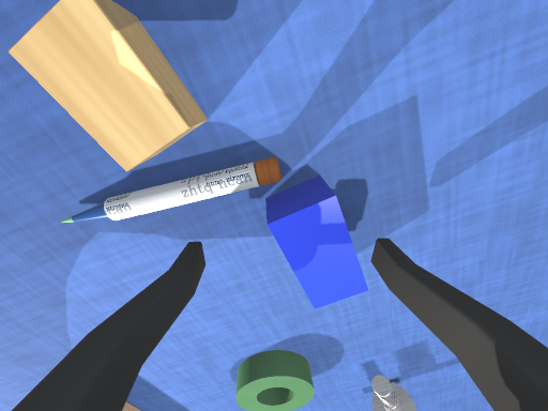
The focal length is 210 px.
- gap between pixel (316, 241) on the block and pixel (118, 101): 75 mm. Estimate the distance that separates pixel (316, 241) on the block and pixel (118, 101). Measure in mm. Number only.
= 75
